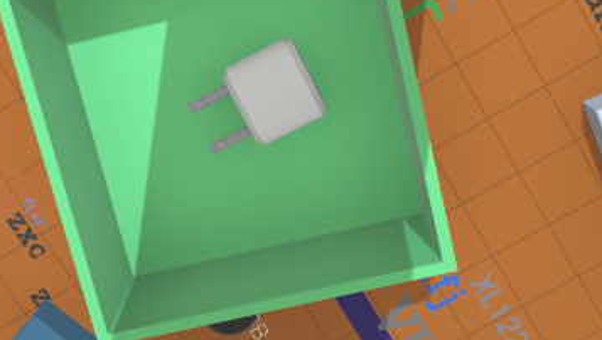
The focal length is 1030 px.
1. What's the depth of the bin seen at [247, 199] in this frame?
About 43.2 centimetres
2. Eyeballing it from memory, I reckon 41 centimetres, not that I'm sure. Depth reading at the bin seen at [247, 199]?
About 43.2 centimetres
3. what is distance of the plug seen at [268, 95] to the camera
About 40.6 centimetres
